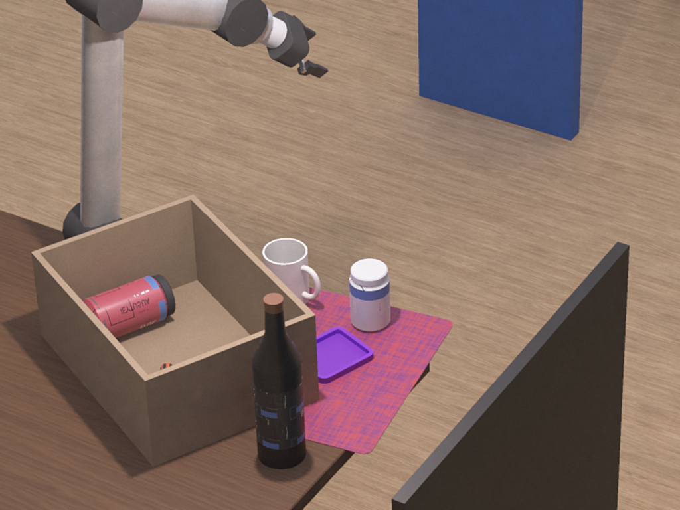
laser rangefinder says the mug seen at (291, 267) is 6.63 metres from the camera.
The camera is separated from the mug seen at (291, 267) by 6.63 metres.
